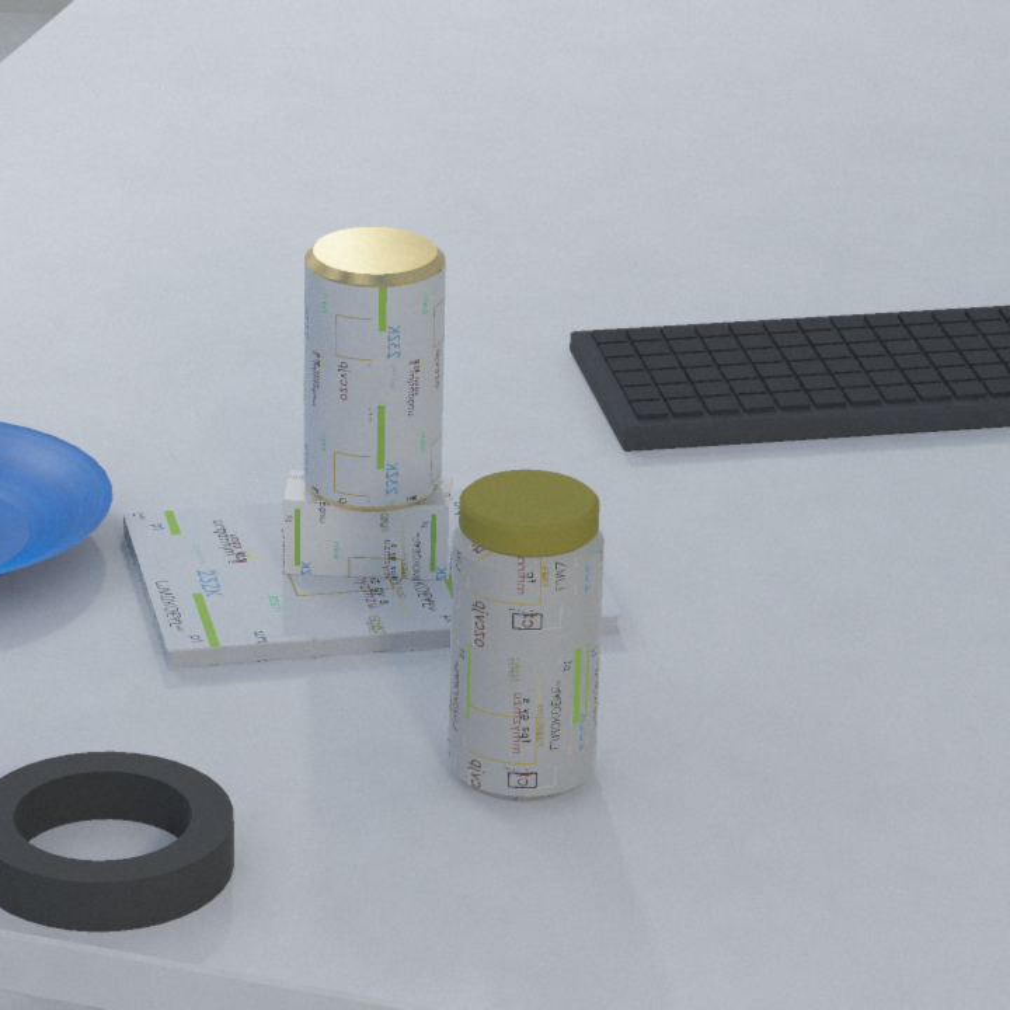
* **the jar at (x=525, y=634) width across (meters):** 0.06
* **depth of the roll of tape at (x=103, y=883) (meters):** 1.76
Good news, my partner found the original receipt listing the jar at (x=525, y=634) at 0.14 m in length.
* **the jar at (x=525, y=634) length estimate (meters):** 0.14
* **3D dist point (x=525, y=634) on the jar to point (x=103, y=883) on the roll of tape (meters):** 0.21
